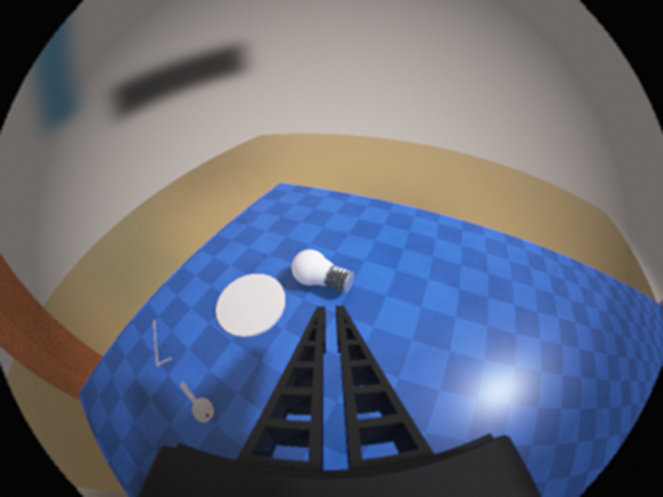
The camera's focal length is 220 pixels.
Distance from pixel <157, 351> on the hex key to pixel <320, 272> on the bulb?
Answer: 242 mm
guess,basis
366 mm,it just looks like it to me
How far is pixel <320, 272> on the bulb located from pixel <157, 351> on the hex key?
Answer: 242 mm
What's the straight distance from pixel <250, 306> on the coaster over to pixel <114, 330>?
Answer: 2067 mm
